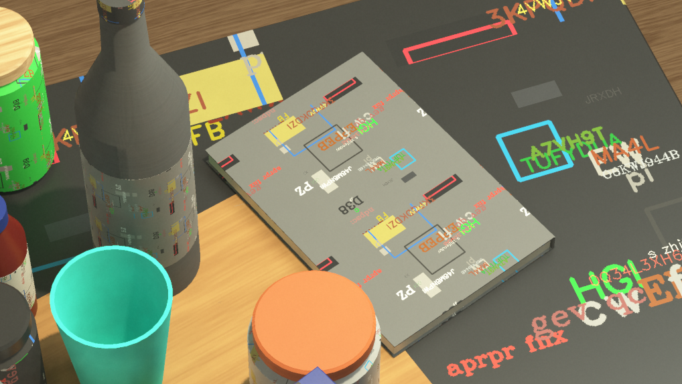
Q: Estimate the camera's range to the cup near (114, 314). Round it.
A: Its depth is about 1.7 m.
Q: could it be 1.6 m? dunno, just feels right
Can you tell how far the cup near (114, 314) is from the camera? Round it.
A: That's 1.7 m.
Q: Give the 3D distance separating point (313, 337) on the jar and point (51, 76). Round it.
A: roughly 1.2 m
